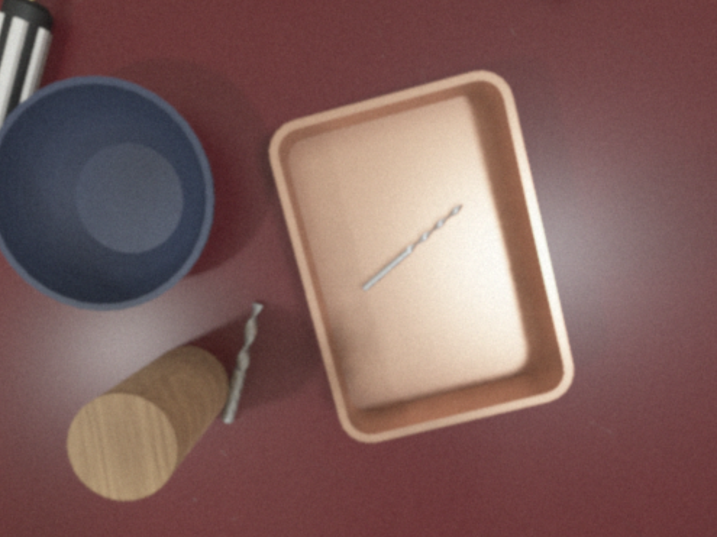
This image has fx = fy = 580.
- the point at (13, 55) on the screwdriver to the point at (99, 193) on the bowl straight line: 67 mm
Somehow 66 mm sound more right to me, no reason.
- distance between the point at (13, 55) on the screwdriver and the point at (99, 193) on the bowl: 67 mm
